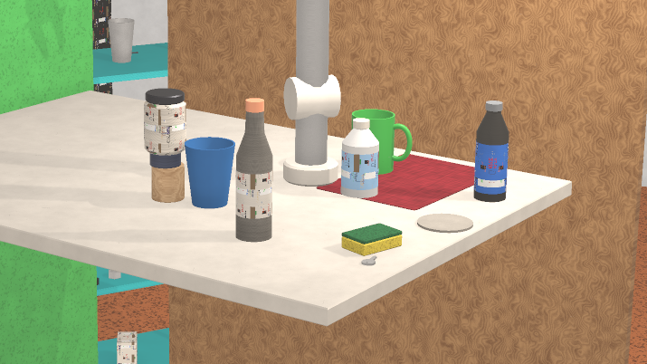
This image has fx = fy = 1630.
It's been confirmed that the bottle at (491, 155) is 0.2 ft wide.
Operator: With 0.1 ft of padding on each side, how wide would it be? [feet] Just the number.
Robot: 0.4
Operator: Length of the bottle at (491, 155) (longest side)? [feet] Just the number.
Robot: 0.6
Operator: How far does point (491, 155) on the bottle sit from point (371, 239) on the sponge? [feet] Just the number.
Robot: 1.3
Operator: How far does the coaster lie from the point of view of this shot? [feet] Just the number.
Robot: 9.9
